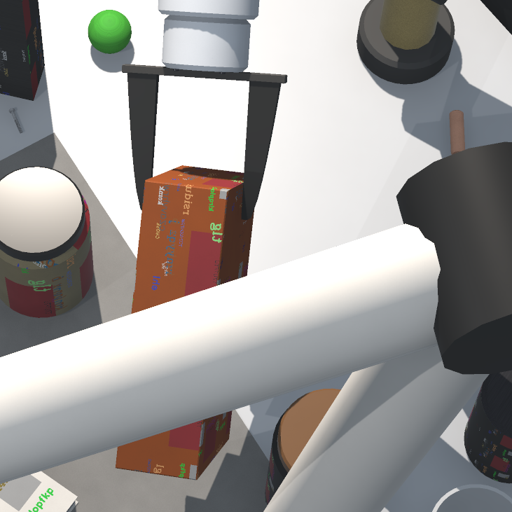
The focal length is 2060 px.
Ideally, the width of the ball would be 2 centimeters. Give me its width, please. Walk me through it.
Depth ≈ 185.6 cm
Endpoints: (87, 31), (131, 31)
Apparent size = 131 - 87 = 44 px
Physical size = depth × apparent size / focal length = 185.6 × 44 / 2060 = 4.0 cm
